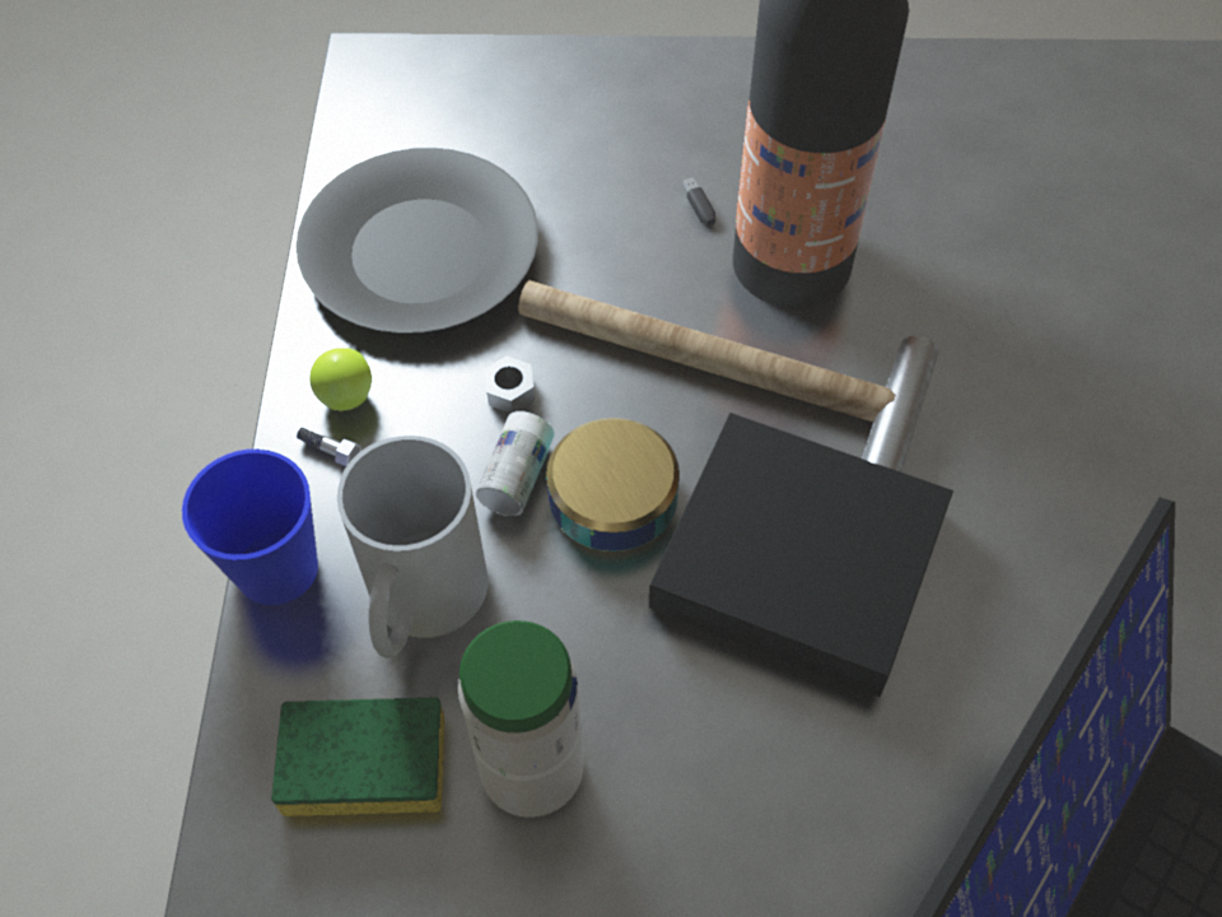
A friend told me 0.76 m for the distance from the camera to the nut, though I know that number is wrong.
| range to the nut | 0.94 m |
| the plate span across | 0.18 m |
